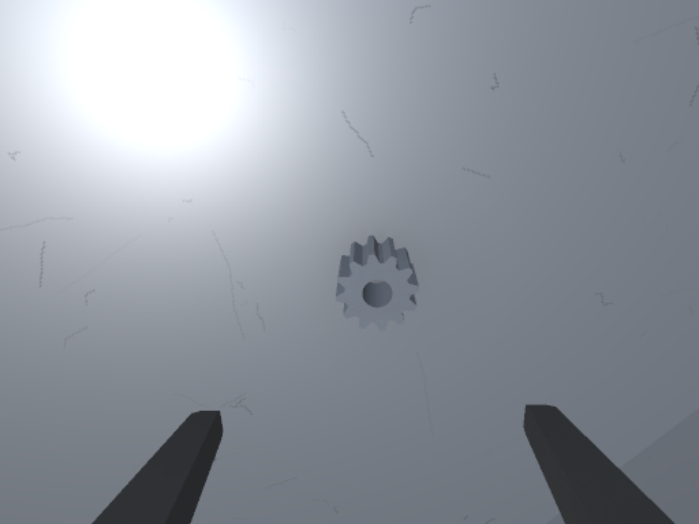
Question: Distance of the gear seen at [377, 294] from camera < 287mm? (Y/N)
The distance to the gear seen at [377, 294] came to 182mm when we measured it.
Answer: Y.

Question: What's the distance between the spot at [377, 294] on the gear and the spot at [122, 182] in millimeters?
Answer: 106mm.

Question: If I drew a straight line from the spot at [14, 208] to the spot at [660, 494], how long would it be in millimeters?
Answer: 1518mm.

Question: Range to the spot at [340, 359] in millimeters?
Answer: 205mm.

